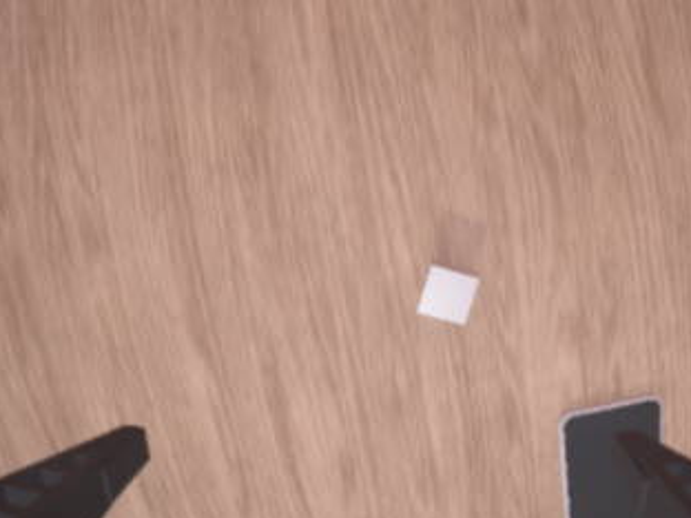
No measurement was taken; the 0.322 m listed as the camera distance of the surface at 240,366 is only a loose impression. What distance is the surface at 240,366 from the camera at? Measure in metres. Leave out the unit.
0.368
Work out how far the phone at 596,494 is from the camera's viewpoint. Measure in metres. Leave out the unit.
0.345
